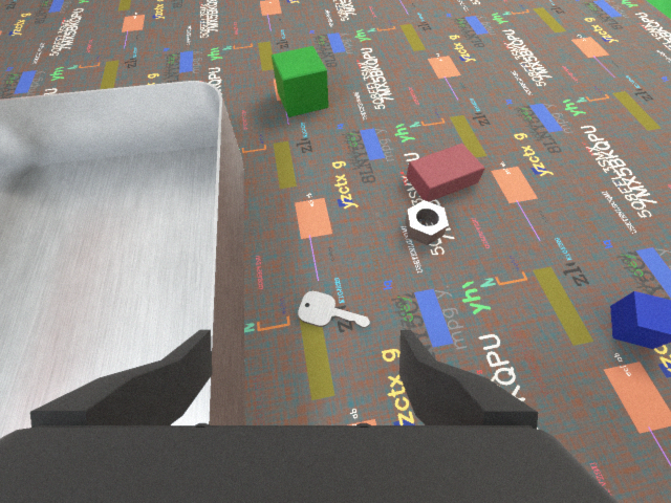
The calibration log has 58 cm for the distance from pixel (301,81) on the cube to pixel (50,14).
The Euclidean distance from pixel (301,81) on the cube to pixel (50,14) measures 58 cm.
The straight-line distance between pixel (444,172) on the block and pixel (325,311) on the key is 21.4 cm.
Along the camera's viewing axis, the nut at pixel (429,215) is 41.6 cm out.
